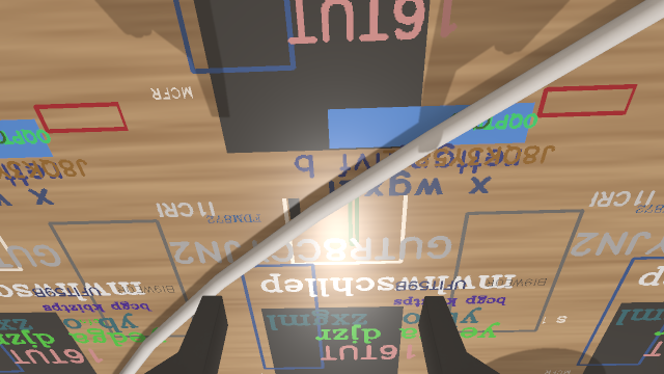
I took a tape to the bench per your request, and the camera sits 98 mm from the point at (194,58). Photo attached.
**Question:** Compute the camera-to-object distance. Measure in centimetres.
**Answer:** 9.8 centimeters

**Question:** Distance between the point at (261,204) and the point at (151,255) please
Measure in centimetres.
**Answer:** 4.3 centimeters

